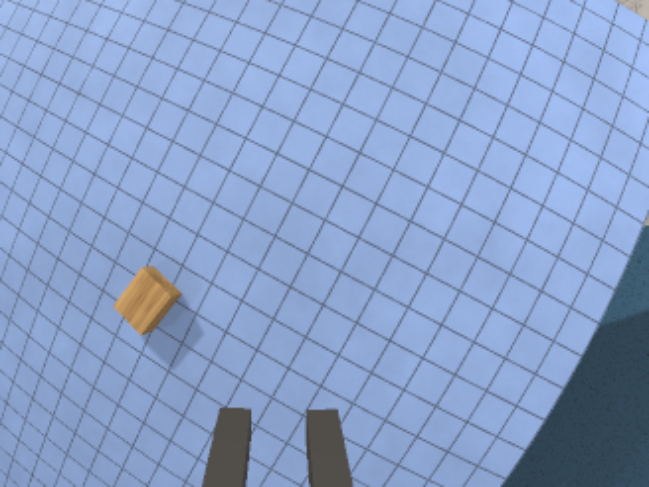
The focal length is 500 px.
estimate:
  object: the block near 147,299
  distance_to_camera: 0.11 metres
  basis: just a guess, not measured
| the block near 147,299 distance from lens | 0.3 metres |
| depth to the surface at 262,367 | 0.307 metres |
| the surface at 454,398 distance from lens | 0.291 metres |
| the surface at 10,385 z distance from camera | 0.336 metres |
